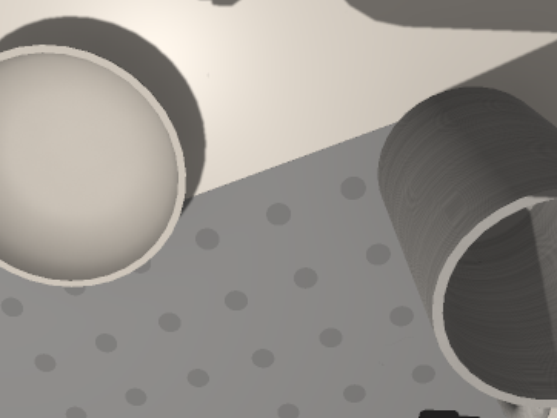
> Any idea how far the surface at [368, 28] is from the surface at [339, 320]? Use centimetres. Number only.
13.8
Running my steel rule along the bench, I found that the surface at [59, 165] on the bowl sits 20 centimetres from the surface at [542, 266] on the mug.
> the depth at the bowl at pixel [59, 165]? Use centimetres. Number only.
29.5
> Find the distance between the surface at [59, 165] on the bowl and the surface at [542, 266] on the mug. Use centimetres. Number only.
20
